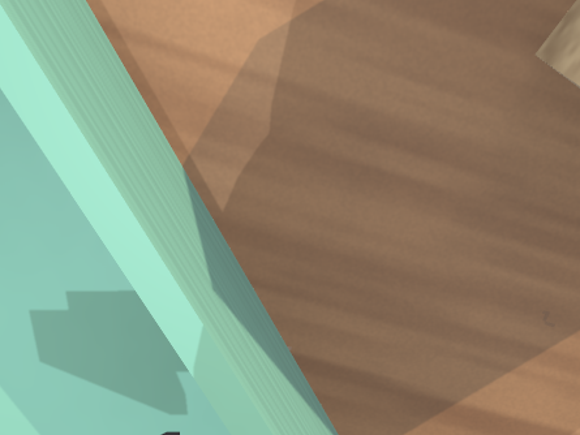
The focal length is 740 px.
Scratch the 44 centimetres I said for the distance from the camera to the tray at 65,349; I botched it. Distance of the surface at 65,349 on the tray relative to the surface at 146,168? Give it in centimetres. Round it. Close to 4 centimetres.
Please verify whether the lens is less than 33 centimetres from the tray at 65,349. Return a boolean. True
